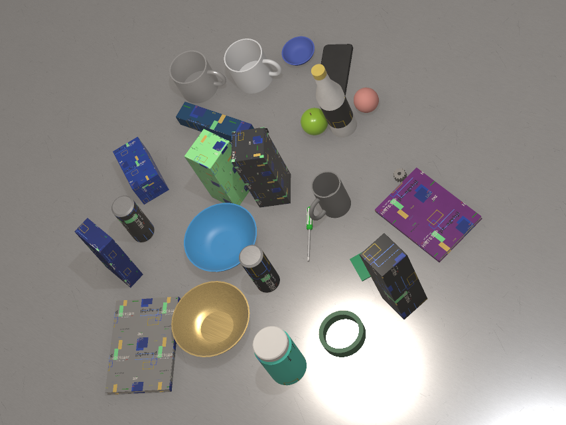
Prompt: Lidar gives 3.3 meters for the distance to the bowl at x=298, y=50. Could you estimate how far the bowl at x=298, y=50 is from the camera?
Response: 3.3 meters.

